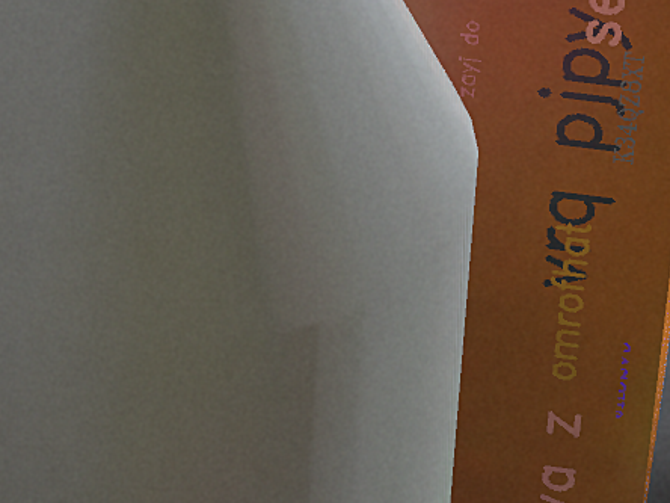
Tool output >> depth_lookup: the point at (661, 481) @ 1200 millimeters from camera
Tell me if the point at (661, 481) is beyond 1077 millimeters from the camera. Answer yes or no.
yes
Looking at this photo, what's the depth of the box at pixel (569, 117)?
about 1038 millimeters
